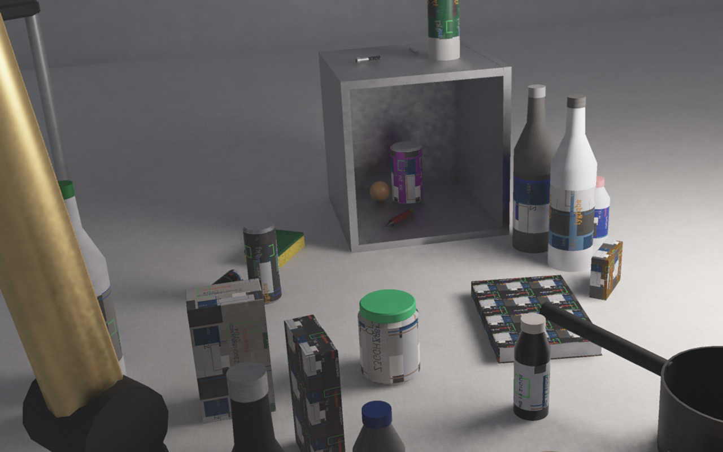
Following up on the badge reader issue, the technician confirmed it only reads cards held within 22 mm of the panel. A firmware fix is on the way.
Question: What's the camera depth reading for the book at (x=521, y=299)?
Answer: ~1309 mm

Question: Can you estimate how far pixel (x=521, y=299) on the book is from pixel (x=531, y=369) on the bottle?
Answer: ~290 mm

